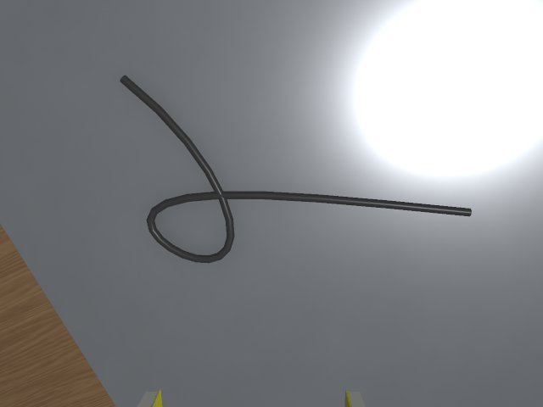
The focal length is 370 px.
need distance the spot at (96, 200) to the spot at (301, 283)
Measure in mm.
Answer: 191
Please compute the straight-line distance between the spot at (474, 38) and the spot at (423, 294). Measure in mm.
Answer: 213
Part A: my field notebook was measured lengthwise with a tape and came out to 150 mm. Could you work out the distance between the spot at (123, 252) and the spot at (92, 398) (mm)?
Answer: 1407
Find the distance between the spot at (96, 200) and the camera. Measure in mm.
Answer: 319
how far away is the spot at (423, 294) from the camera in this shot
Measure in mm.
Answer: 332
